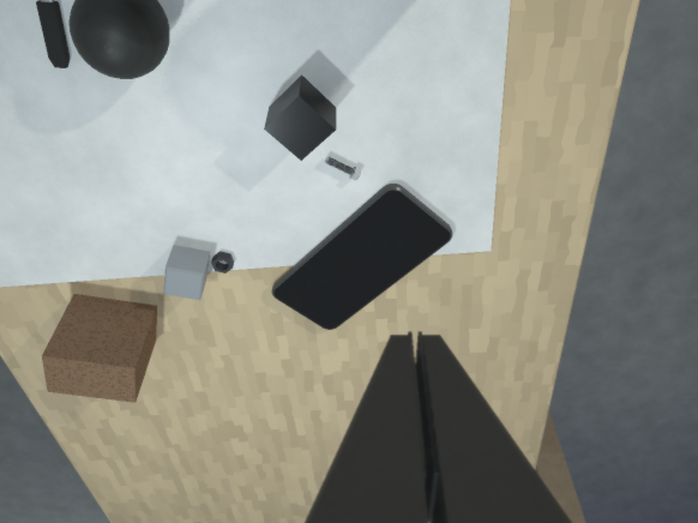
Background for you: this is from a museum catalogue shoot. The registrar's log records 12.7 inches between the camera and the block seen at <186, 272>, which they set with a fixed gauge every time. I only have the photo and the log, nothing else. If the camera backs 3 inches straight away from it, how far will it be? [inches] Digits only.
15.7
